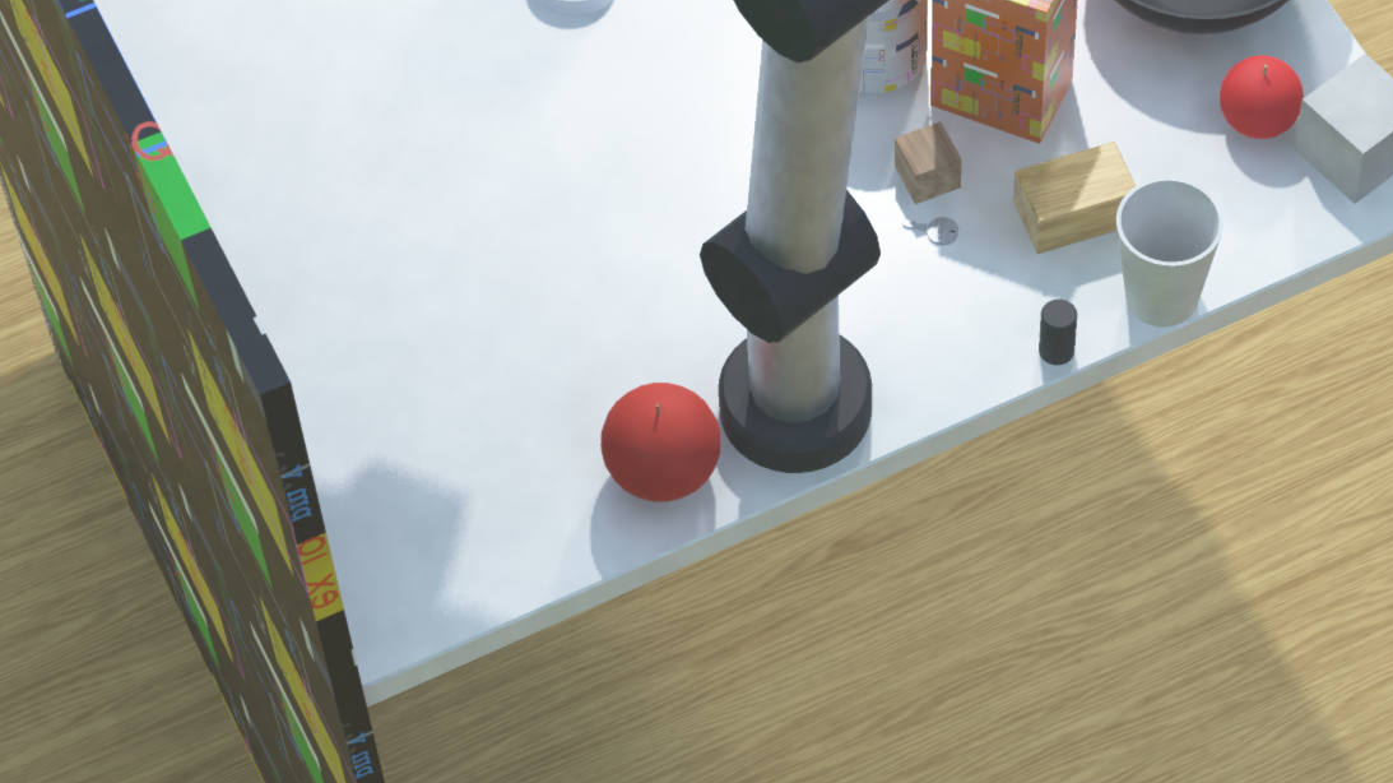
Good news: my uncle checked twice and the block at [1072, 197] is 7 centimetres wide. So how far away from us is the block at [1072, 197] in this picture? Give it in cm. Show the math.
True span = 7.0 cm (your figure)
Edge pixels: (1019, 214), (1132, 180)
Span in pixels = √((1132 − 1019)² + (214 − 180)²) = 118 px
Focal length ≈ 4060 px
Distance from the camera = focal length × true span ÷ span in pixels = 4060 × 7.0 ÷ 118 = 240.8 cm
